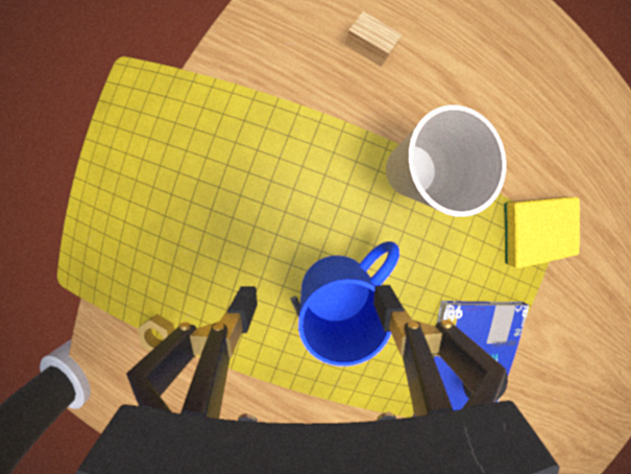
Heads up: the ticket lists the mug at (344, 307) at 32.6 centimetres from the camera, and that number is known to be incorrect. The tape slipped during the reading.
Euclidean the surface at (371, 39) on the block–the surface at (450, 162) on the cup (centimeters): 14
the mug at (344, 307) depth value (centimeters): 32.3
